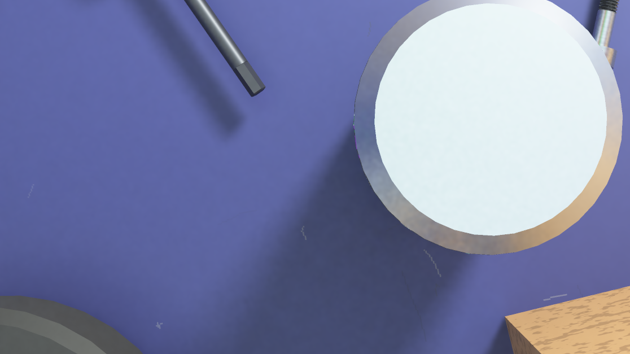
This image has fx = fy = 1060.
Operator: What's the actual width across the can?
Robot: 0.052 metres.
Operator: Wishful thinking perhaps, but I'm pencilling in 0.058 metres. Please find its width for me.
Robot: 0.052 metres.
